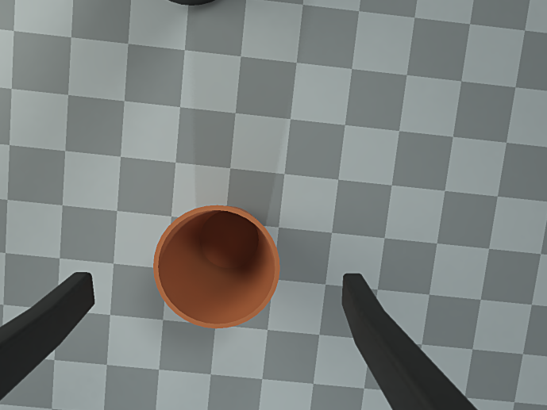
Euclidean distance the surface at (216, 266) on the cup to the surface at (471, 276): 21.6cm
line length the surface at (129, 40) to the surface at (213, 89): 7.6cm
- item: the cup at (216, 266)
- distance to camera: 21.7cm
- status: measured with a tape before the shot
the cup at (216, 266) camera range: 21.7cm
